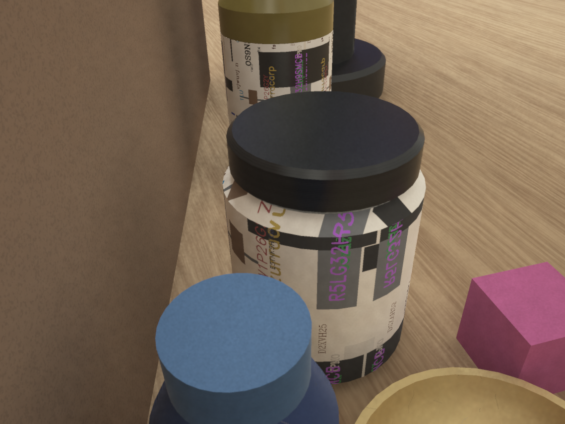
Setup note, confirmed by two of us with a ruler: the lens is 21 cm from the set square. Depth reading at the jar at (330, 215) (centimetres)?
Approx. 14 cm
